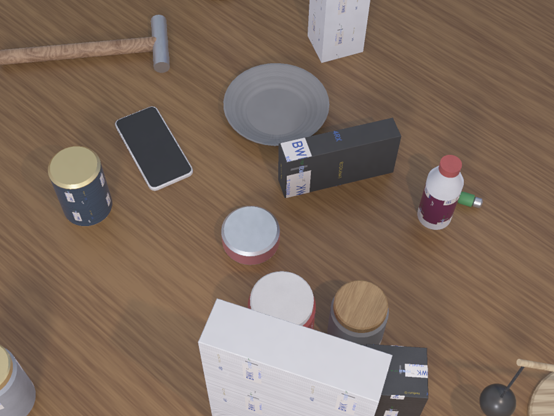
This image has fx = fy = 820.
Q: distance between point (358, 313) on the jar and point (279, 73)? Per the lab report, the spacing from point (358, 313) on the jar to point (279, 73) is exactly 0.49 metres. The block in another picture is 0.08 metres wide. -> 0.49 metres.
